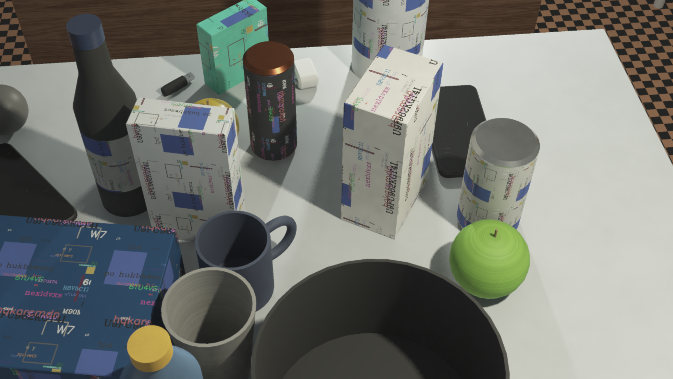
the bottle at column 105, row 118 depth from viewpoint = 78.5 cm
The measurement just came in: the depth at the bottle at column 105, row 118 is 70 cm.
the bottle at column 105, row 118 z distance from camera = 70 cm
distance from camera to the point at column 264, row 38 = 90.3 cm
